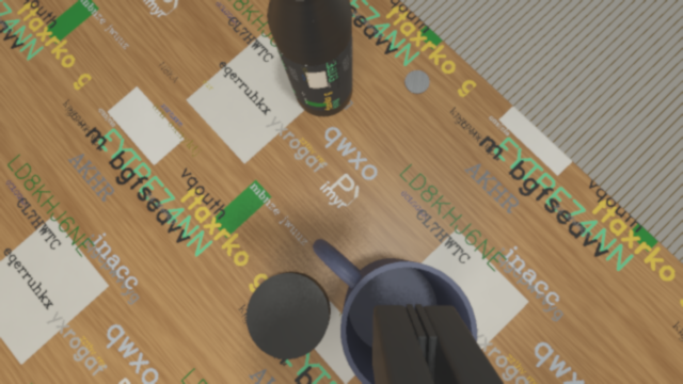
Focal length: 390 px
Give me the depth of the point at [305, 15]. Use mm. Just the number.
198
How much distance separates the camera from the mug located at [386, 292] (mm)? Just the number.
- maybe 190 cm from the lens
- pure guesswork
298
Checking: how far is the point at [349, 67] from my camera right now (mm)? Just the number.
268
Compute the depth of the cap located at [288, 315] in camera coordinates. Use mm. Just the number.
283
